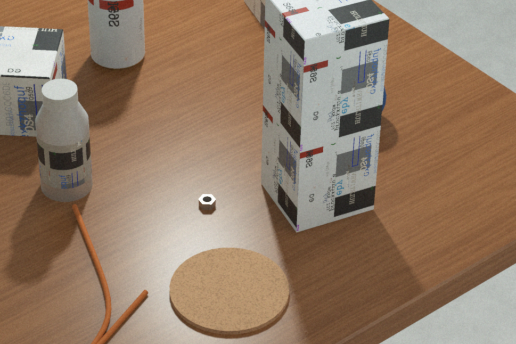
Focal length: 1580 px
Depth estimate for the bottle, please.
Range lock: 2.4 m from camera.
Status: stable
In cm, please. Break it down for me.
Depth ~ 240.0 cm (from the question)
There's nothing to calculate: the depth is 240.0 cm.
